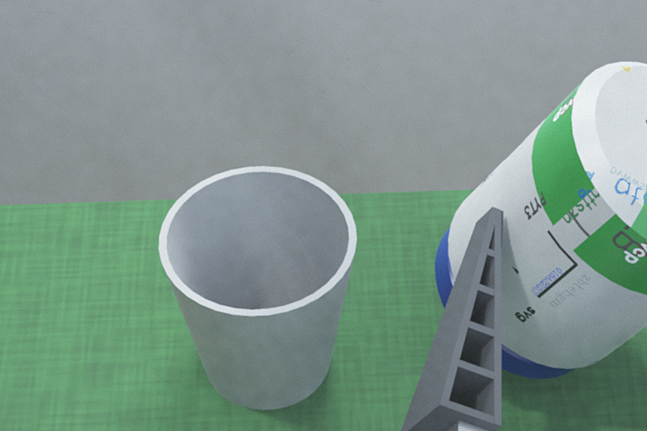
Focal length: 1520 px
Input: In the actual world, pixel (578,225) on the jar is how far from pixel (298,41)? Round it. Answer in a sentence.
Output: Taking depth into account, pixel (578,225) on the jar and pixel (298,41) are 0.47 m apart.
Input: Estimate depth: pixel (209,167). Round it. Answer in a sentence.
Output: Seen from the camera, pixel (209,167) lies at a depth of 1.09 m.
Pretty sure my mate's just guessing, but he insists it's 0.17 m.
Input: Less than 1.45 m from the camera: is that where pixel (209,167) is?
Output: yes
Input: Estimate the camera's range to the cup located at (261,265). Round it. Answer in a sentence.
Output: The range from the camera to the cup located at (261,265) is 0.67 m.
